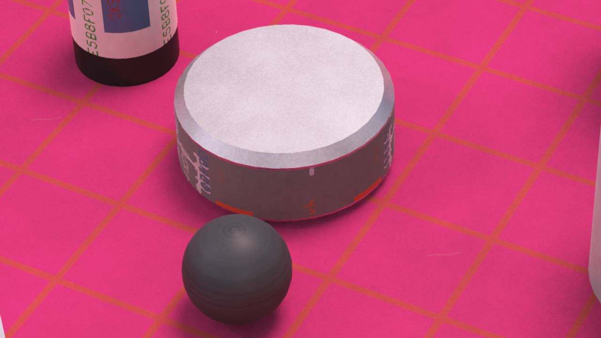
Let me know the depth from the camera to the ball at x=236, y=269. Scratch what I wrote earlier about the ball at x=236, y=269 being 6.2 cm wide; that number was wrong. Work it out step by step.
True size ≈ 3.9 cm
Edge pixels: (181, 269), (291, 269)
Size in the image = 291 - 181 = 110 px
Focal length ≈ 2130 px
Distance from the camera = focal length * true size / size in the image = 2130 * 3.9 / 110 = 75.5 cm
